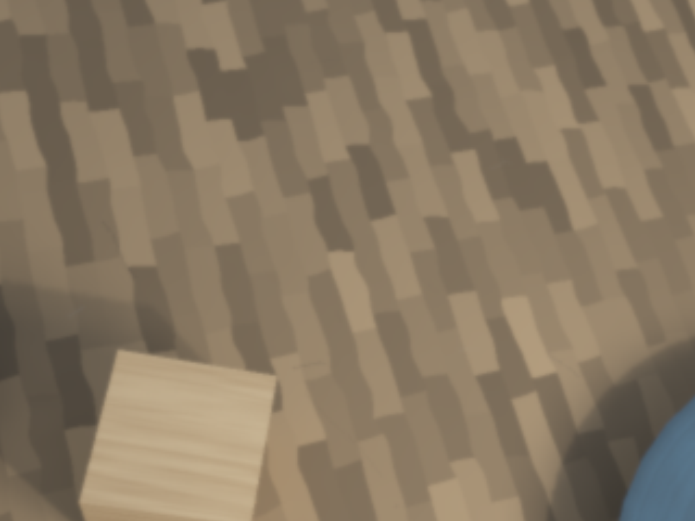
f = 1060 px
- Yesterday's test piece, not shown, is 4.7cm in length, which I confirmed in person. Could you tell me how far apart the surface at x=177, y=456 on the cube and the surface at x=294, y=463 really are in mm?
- I'd say 65 millimeters.
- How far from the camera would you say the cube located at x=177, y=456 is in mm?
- Around 333 millimeters.
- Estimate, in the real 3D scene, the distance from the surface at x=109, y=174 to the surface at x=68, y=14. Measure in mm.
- Somewhere around 80 millimeters.
